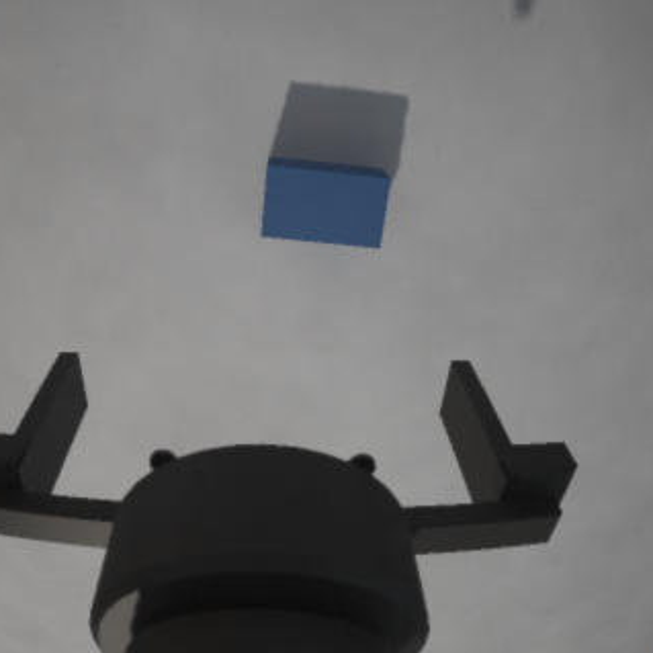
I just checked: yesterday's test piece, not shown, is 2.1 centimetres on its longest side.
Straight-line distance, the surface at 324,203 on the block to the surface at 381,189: 2 centimetres.
